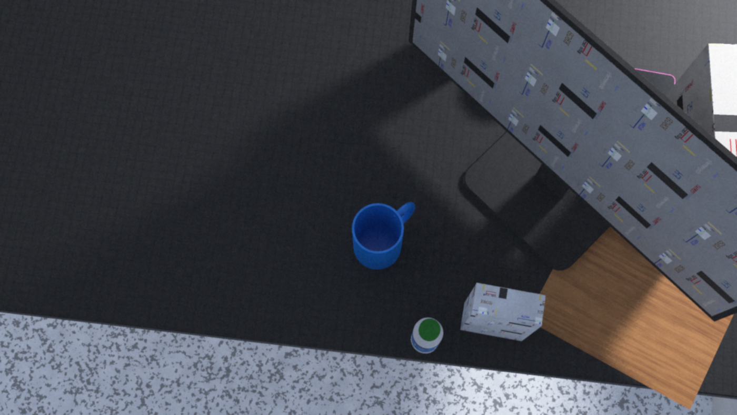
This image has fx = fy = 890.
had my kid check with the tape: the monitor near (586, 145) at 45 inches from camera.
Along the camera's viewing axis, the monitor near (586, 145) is 45 inches out.
